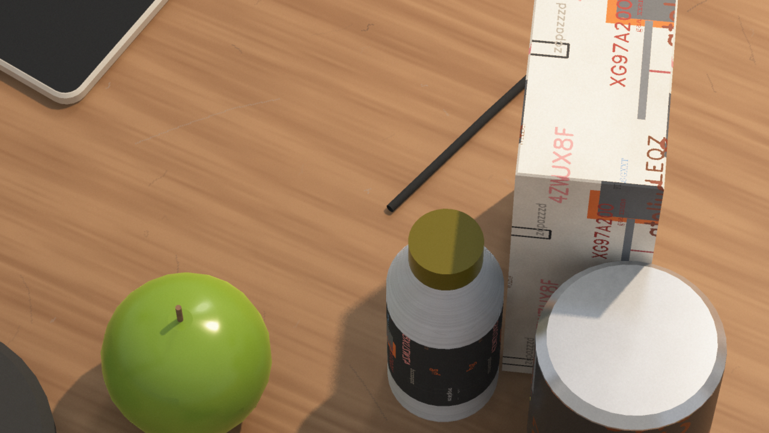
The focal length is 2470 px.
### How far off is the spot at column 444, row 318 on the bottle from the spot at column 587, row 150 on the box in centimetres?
9.8 centimetres

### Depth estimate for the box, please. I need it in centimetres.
93.8 centimetres

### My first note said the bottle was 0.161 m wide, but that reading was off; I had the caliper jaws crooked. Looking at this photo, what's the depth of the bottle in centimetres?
98.8 centimetres

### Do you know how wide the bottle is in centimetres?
4.7 centimetres

